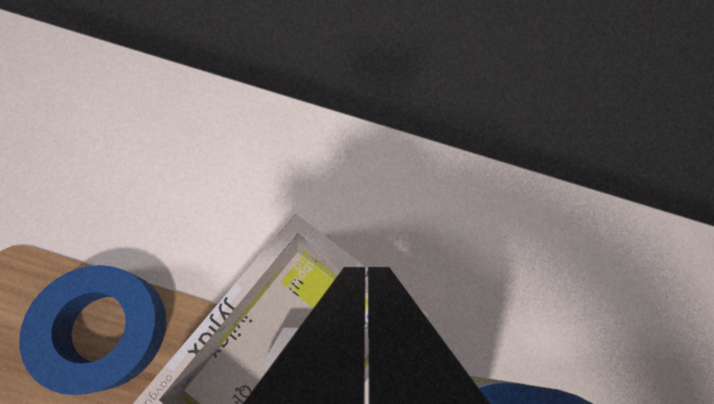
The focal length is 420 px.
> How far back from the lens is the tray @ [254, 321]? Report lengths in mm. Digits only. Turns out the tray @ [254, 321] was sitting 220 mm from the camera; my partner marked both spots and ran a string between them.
220
